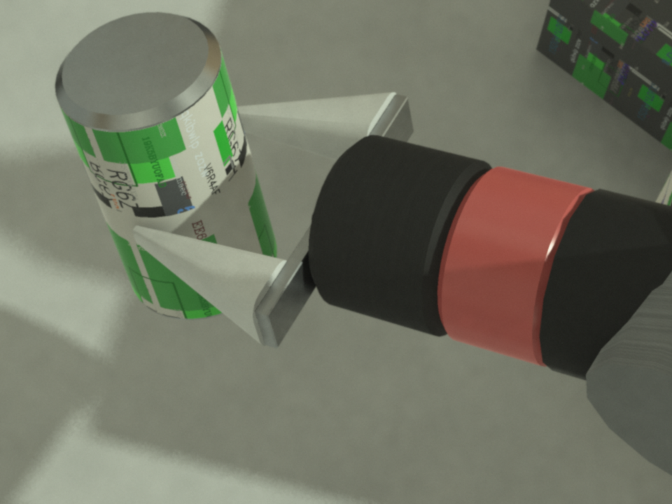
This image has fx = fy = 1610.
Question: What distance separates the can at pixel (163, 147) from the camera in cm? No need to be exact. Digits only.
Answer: 61

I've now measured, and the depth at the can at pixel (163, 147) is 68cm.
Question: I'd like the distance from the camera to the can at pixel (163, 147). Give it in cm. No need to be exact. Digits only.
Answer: 68

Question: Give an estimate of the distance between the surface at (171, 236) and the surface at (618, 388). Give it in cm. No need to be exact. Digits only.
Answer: 21

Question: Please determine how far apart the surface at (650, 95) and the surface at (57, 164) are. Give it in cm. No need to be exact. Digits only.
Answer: 38

